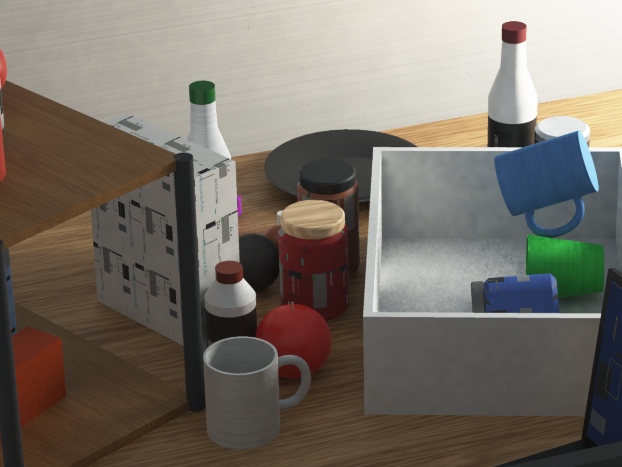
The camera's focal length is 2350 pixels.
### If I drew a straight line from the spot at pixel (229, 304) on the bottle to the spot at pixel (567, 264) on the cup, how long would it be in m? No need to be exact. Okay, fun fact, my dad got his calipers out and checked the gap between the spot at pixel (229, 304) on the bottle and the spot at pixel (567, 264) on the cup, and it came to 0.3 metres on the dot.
0.3 metres

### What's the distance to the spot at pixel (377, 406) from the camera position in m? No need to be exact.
1.9 metres

